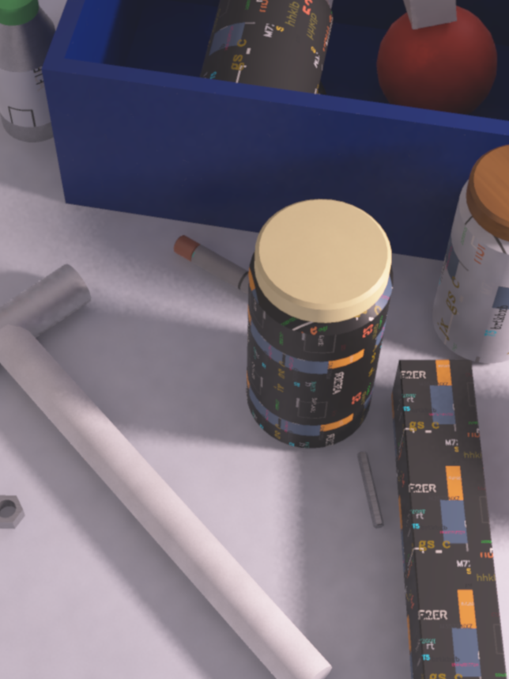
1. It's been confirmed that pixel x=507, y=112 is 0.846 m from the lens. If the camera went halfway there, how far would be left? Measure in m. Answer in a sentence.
That comes to 0.423 m.
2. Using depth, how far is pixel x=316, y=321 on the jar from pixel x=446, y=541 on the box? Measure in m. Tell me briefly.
0.135 m
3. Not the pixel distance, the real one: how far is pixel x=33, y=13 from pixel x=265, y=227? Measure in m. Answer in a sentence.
It comes to 0.24 m.
